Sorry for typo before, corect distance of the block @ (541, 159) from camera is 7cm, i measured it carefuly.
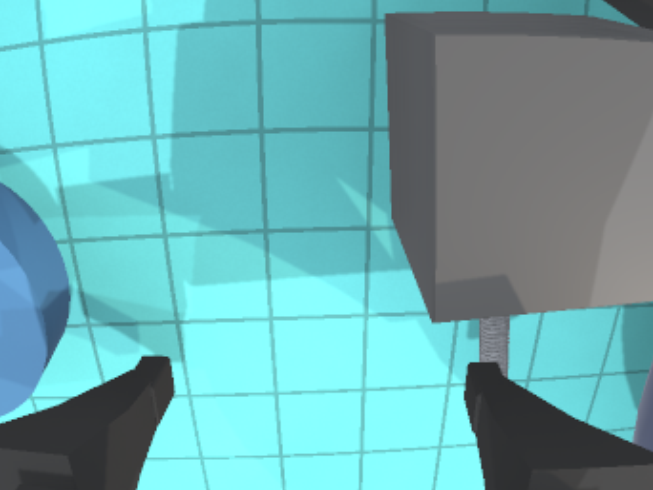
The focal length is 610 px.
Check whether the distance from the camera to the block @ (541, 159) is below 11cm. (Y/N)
Y.
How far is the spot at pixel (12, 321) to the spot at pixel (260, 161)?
5cm.
